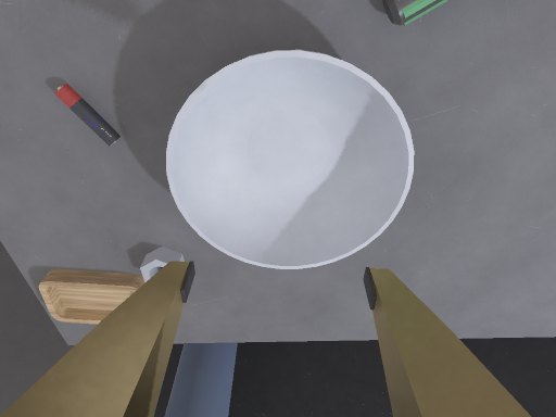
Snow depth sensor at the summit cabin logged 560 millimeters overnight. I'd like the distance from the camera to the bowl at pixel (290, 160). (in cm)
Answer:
25.5
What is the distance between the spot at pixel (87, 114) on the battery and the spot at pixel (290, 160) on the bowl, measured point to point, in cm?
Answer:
13.7
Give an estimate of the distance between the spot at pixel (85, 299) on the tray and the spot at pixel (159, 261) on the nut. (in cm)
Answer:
11
